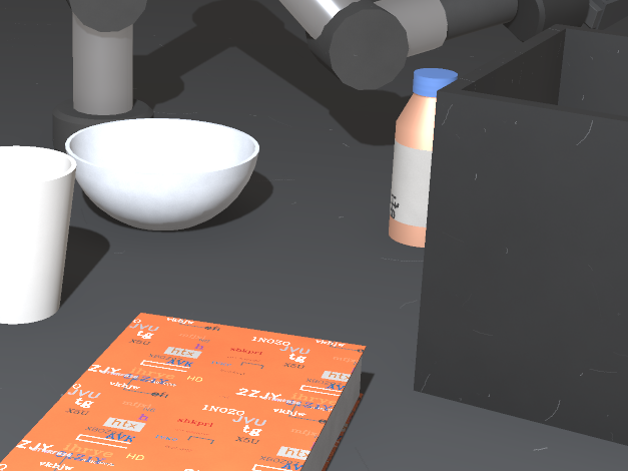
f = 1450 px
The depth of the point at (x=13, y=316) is 857 millimeters.
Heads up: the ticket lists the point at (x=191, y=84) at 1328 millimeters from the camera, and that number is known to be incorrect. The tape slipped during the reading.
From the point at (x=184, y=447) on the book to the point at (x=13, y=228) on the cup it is 222 millimeters.
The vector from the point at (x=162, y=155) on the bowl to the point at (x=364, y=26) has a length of 179 millimeters.
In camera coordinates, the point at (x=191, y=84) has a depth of 1403 millimeters.
